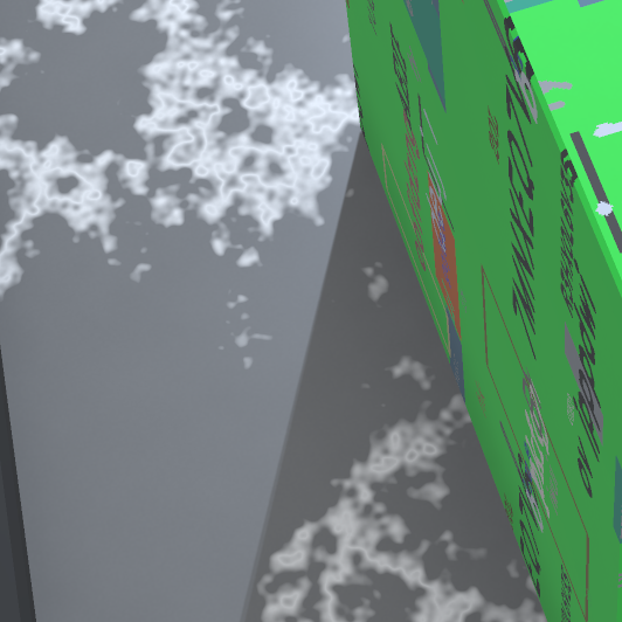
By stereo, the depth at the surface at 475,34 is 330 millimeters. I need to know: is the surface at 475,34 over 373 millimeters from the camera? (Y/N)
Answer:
N.
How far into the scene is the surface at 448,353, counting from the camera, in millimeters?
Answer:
Approximately 449 millimeters.
